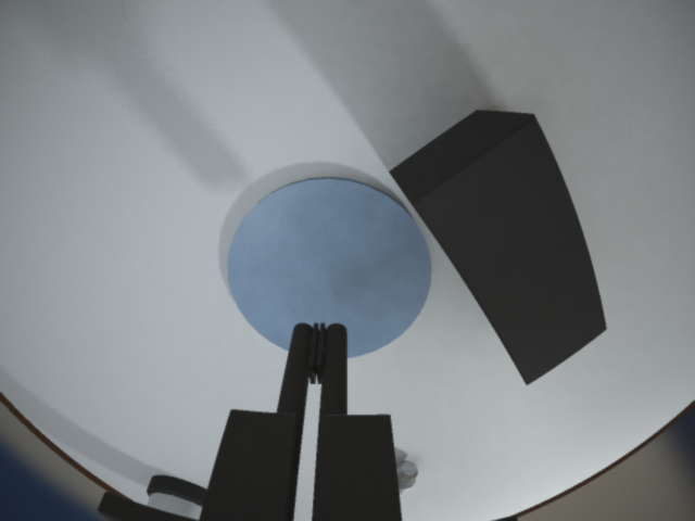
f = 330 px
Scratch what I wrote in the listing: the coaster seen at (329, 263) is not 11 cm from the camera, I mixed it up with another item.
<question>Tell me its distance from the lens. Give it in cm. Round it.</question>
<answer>14 cm</answer>
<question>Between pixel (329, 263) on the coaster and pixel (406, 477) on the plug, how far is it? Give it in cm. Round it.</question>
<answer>18 cm</answer>
